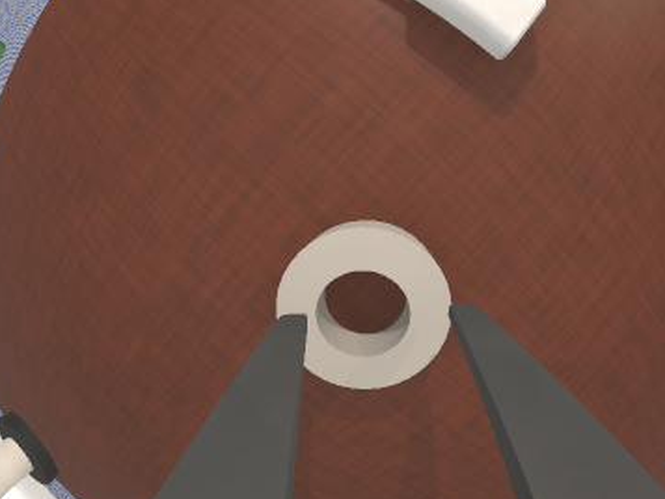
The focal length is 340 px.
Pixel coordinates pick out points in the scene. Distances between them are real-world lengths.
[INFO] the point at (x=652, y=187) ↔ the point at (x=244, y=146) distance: 18.2cm
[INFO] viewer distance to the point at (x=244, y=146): 12.5cm
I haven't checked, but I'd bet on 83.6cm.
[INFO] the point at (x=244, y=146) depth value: 12.5cm
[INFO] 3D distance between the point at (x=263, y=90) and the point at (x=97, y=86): 9.7cm
